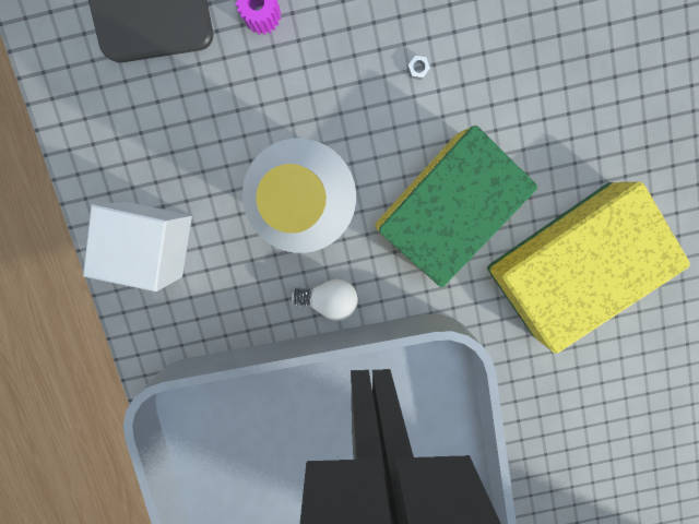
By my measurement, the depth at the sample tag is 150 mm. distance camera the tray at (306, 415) 328 mm
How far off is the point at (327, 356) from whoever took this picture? 282 mm
